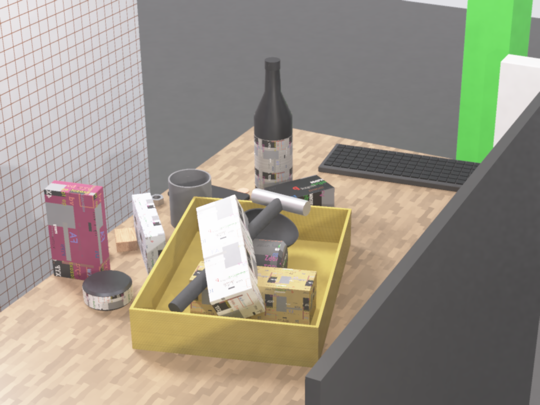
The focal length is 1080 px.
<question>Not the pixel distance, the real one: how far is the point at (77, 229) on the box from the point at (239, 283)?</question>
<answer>~34 cm</answer>
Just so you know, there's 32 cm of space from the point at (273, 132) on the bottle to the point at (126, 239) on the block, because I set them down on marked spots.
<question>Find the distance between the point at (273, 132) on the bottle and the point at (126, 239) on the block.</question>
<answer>32 cm</answer>
